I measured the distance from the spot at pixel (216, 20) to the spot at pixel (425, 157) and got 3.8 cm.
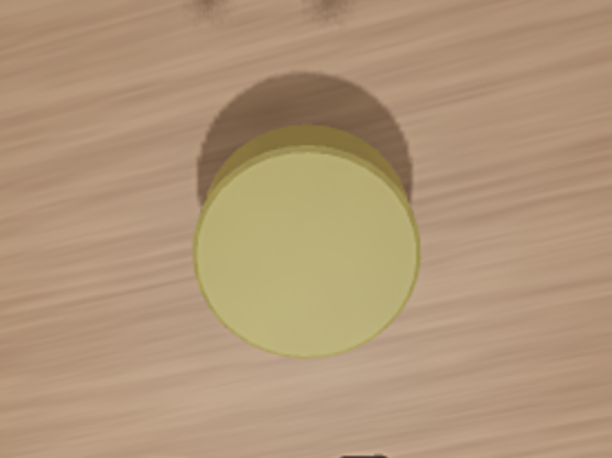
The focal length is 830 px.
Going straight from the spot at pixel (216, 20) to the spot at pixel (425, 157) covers 3.8 cm.
